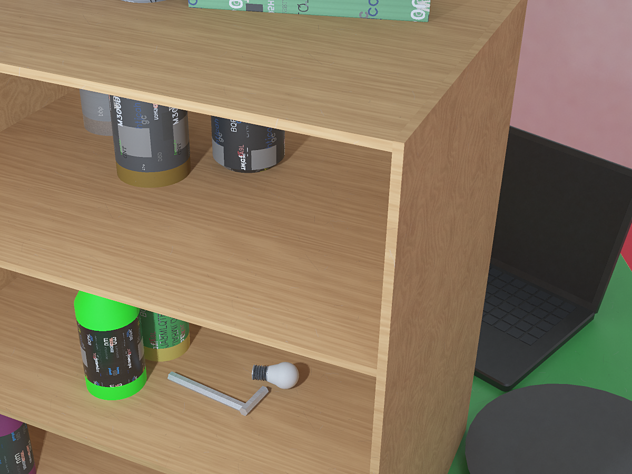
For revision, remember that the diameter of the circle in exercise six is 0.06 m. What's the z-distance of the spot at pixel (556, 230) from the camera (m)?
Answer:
1.193
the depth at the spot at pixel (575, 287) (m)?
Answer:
1.181
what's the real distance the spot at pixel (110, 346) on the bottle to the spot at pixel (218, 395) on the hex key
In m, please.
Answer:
0.102
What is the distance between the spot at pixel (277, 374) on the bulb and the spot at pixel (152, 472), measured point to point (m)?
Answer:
0.228
